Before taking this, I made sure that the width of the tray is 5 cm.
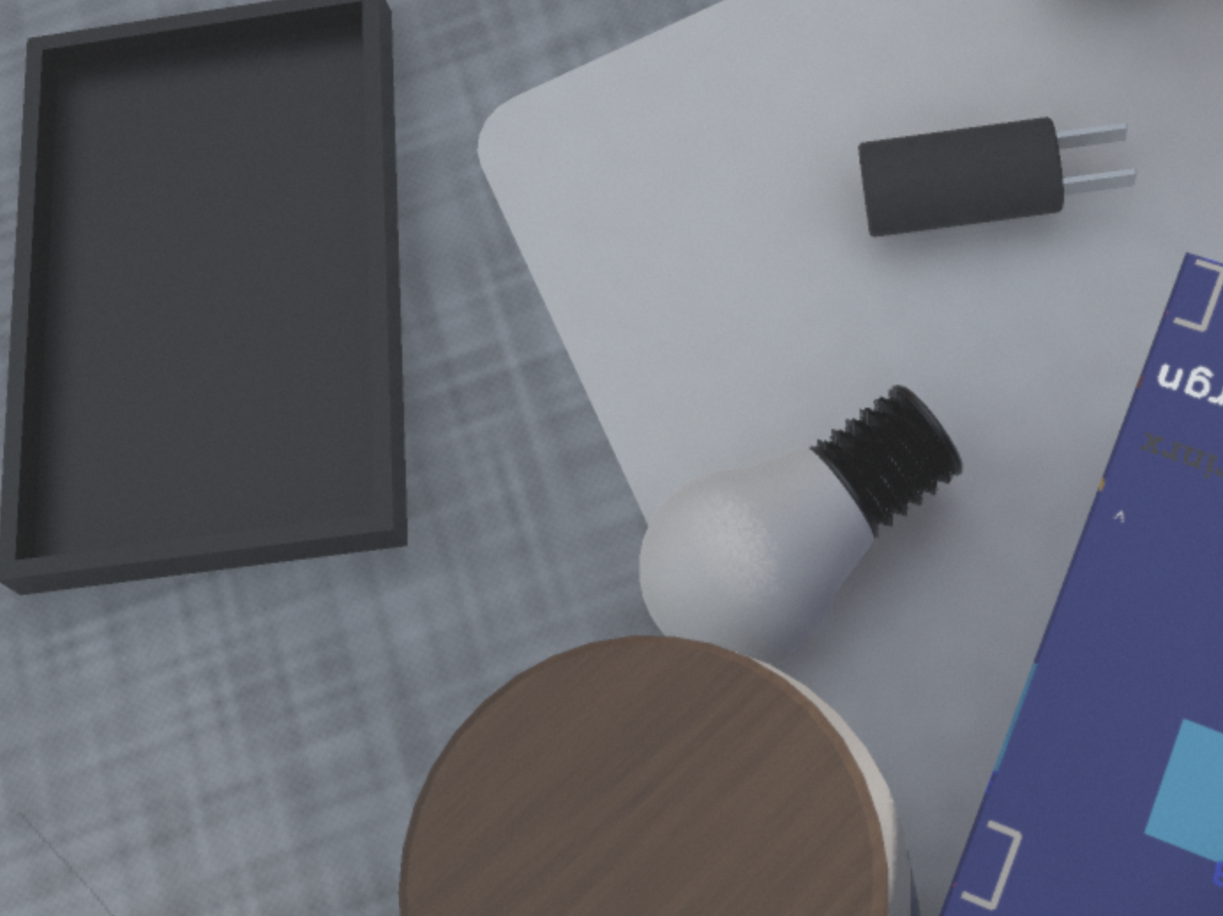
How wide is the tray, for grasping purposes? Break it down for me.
Real size ≈ 5.0 cm (your figure)
No estimate is needed, so the answer is 5.0 cm.
